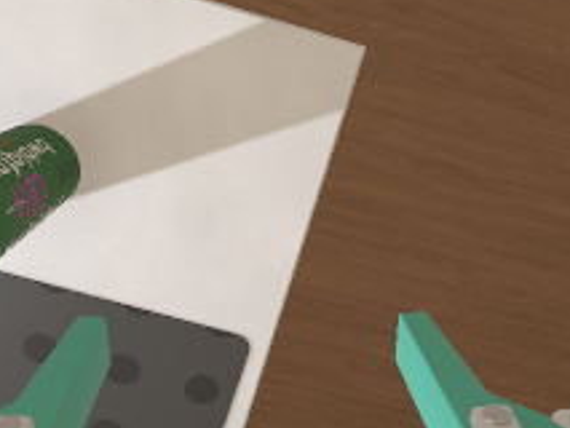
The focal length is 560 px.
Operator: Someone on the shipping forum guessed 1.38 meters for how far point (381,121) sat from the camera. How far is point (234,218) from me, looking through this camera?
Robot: 0.36 meters
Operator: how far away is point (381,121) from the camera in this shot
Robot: 1.21 meters
